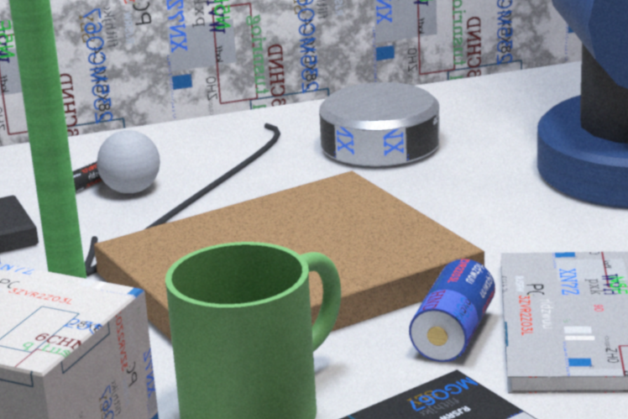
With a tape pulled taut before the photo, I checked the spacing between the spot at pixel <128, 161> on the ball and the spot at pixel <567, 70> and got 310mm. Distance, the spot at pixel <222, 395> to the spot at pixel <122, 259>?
Approximately 155mm
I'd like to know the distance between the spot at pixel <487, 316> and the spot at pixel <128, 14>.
Approximately 412mm
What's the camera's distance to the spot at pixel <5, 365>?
Approximately 387mm
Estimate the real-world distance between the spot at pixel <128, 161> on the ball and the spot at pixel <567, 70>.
310mm
